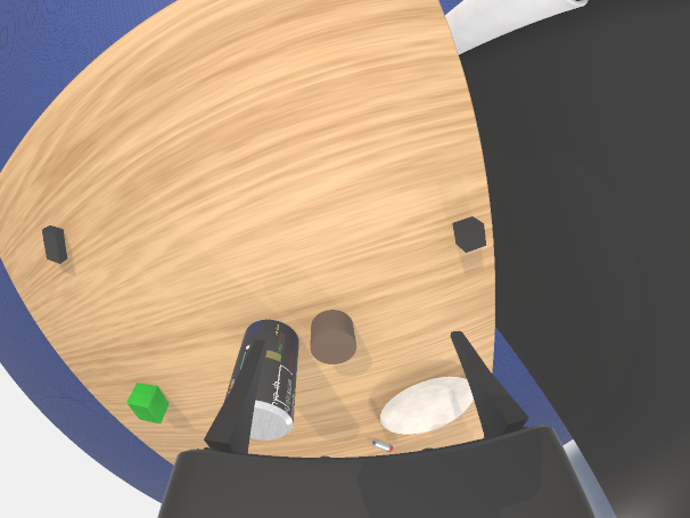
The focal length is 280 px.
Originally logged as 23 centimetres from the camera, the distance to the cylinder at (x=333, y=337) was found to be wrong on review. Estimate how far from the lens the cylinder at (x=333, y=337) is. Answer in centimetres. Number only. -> 28.1
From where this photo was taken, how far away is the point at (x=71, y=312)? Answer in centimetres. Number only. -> 29
